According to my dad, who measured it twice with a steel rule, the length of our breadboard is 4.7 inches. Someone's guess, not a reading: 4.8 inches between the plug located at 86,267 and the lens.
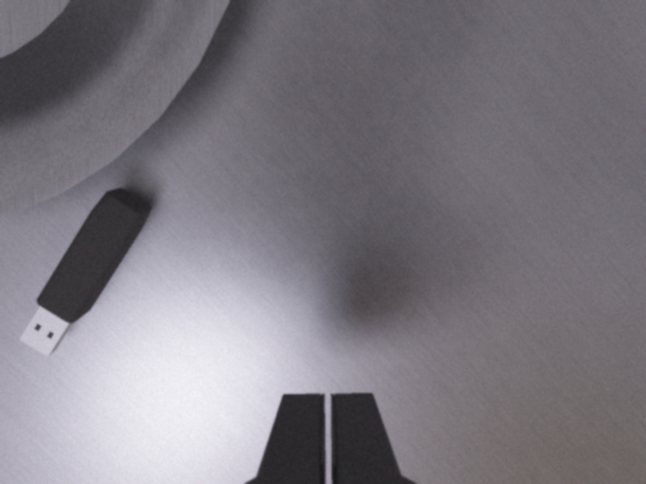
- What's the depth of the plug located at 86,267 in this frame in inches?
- About 5.1 inches.
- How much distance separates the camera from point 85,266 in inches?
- 5.1 inches or so.
